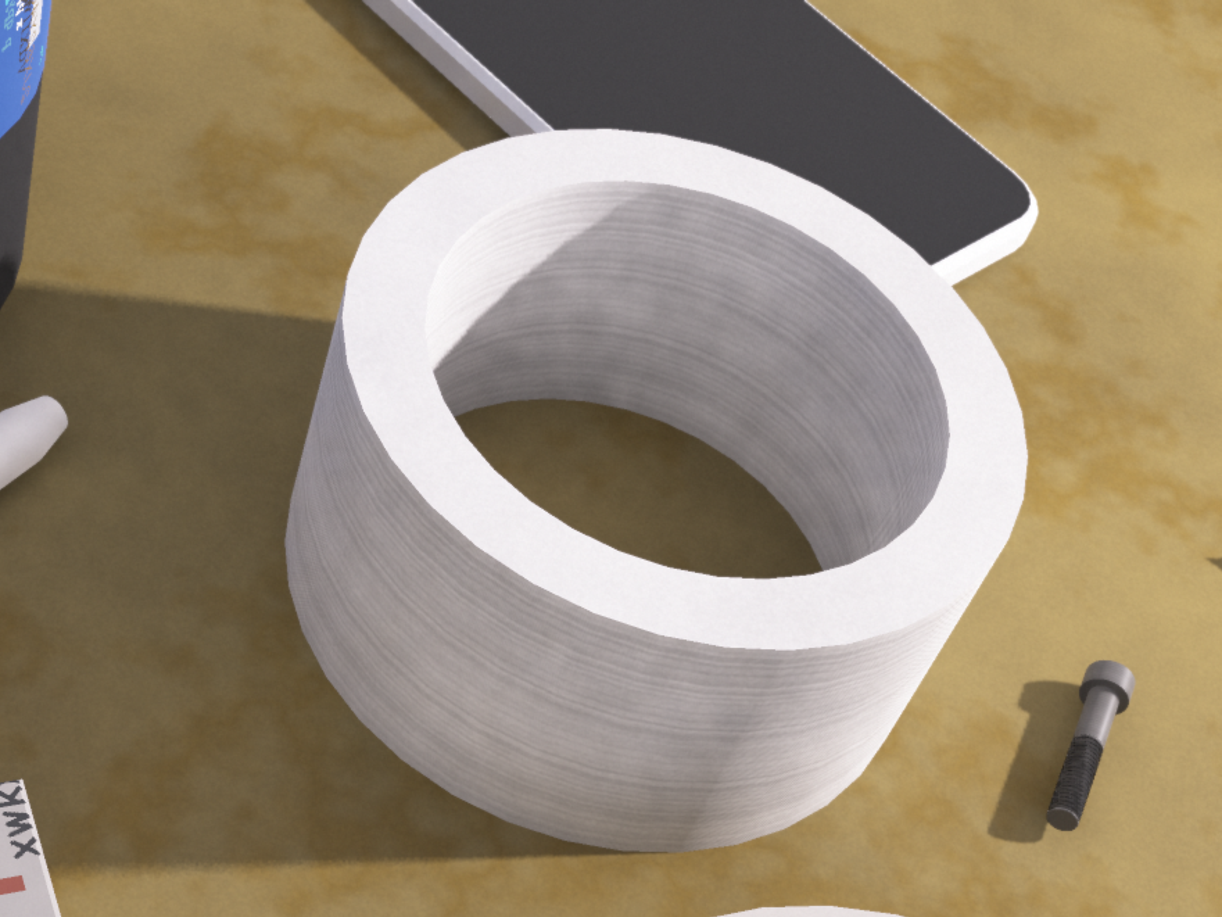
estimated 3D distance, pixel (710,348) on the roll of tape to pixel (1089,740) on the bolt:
84 mm
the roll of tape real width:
93 mm
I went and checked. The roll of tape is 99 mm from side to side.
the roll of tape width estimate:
99 mm
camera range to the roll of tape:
404 mm
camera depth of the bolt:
385 mm
